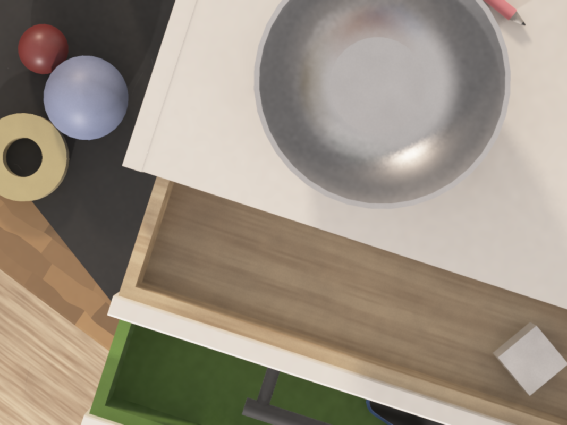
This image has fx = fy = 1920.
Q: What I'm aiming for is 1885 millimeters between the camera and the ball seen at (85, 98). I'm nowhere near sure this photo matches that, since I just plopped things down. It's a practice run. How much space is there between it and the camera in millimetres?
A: 1491 millimeters.
